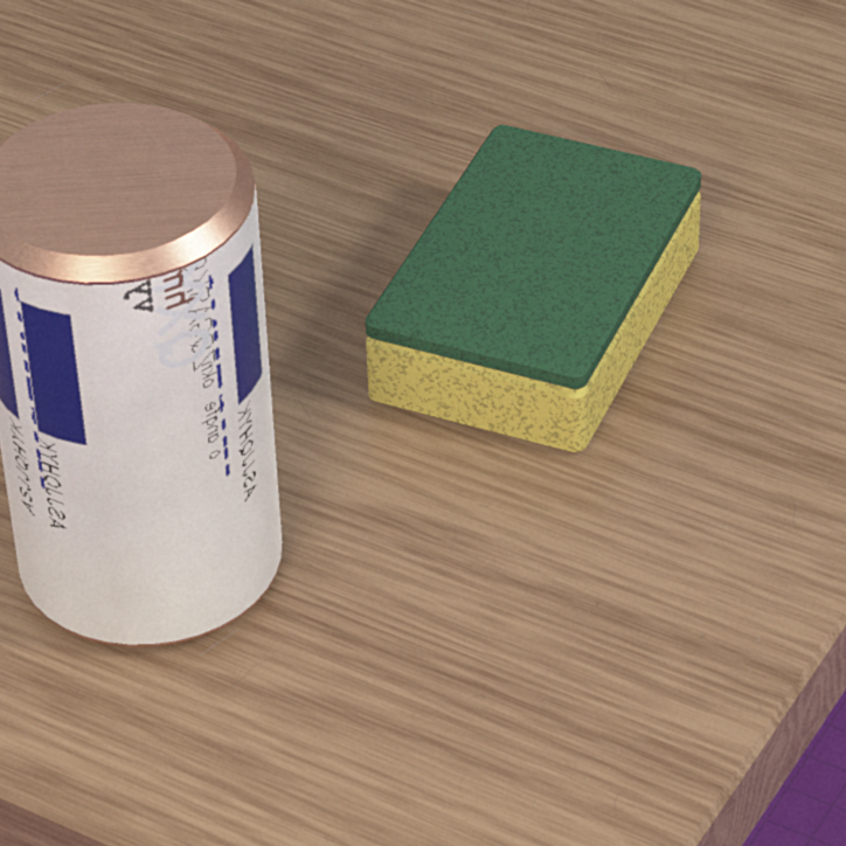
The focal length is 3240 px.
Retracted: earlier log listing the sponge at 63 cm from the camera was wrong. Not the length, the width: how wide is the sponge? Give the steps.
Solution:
Distance from the camera ~ 86.9 cm
Edges: (429, 224), (642, 345)
Size in pixels = sqrt((642 - 429)**2 + (345 - 224)**2) = 245 px
Physical size = distance from the camera * size in pixels / focal length = 86.9 * 245 / 3240 = 6.6 cm
